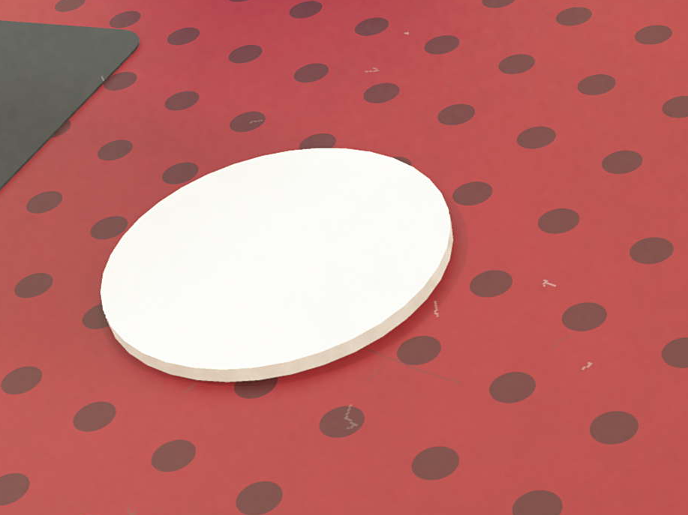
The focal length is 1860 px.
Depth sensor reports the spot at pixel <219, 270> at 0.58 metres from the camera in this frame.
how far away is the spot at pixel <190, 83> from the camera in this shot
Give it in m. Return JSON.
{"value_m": 0.688}
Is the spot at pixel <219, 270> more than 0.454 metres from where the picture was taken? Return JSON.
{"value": true}
